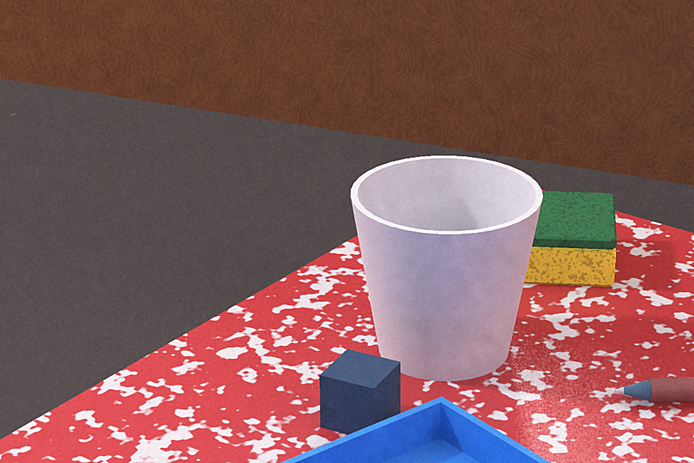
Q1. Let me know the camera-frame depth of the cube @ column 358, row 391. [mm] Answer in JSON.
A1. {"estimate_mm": 840}

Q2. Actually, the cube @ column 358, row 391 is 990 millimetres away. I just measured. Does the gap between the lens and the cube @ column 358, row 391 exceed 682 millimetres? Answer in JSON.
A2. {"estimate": true}

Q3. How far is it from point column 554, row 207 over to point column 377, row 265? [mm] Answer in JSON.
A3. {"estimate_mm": 187}

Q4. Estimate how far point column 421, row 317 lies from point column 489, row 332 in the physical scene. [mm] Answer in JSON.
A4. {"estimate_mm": 40}

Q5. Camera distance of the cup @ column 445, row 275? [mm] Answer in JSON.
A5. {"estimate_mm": 1014}

